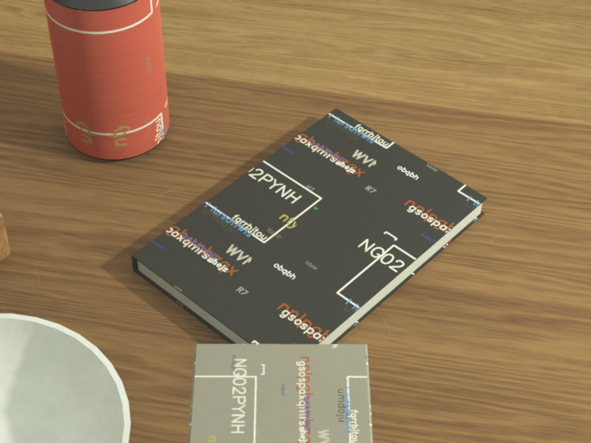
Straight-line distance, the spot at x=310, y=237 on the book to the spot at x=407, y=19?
They're about 165.2 cm apart.
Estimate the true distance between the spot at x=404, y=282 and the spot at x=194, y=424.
Close to 28.2 cm.
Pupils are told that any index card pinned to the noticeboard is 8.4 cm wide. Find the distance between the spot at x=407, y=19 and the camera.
229.6 cm, roughly.
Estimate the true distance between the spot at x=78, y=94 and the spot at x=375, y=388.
About 25.1 cm.
